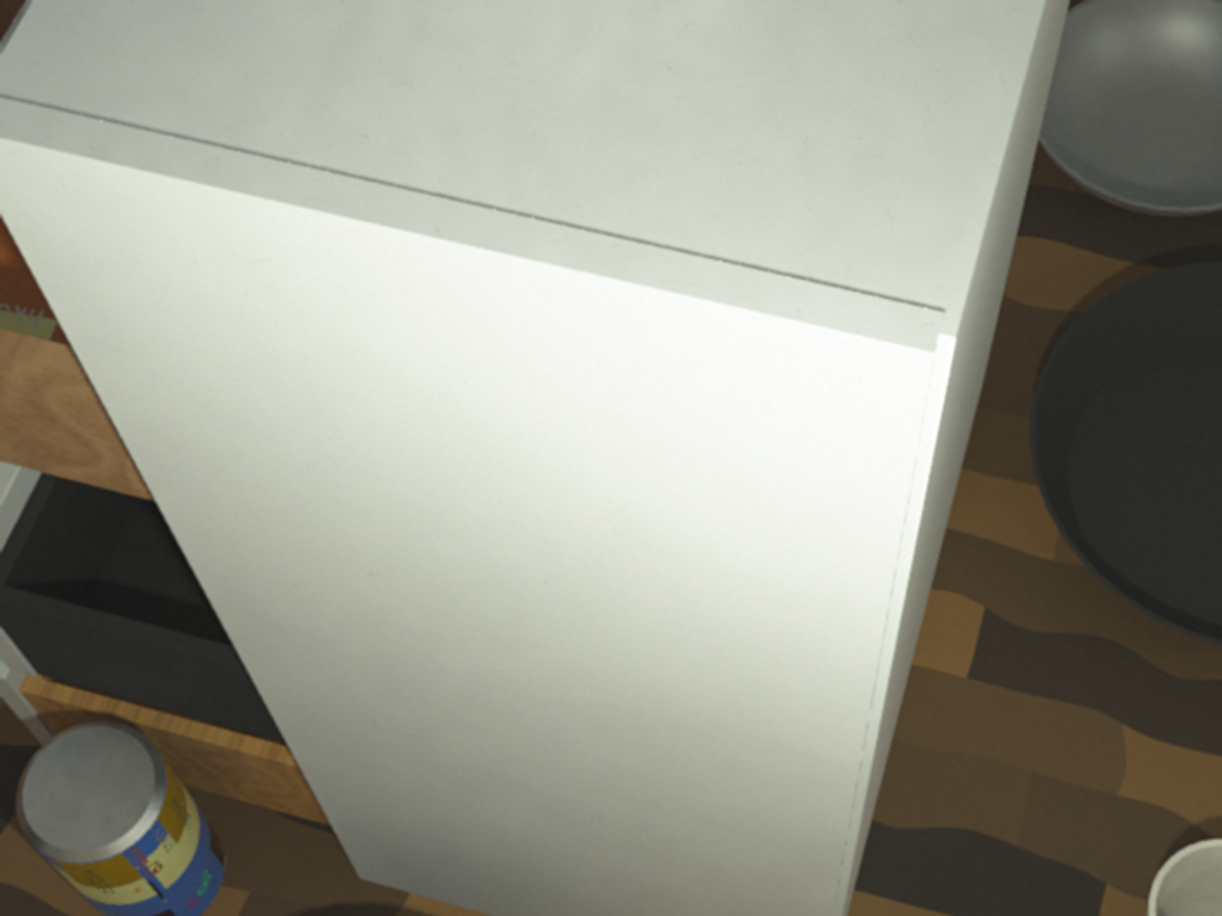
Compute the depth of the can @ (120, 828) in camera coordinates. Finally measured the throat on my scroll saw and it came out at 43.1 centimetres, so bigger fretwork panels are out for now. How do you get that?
Real span: about 6.5 cm
Opposite edges: (70, 882), (176, 776)
Span in the image = sqrt((176 - 70)^2 + (882 - 776)^2) = 150 px
Focal length: about 1910 px
Distance = focal length * real span / span in the image = 1910 * 6.5 / 150 = 82.8 cm
